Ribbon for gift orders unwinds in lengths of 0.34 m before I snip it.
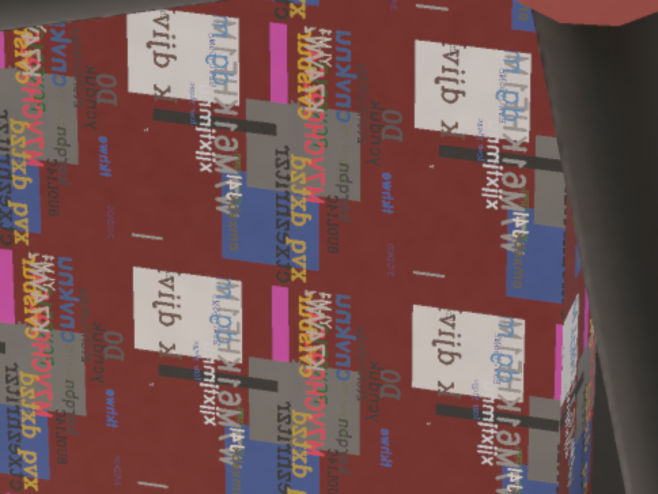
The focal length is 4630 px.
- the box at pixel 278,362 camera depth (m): 1.52
